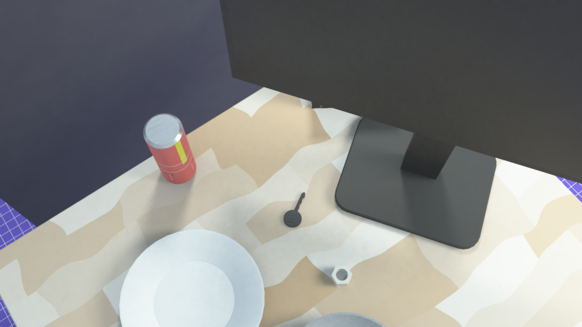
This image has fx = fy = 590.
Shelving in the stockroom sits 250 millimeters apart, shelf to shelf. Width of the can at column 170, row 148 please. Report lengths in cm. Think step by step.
Distance ≈ 81.1 cm
Edge pixels: (153, 157), (187, 140)
Size in pixels = √((187 − 153)² + (157 − 140)²) = 38 px
Actual size = distance × size in pixels / focal length = 81.1 × 38 / 590 = 5.2 cm
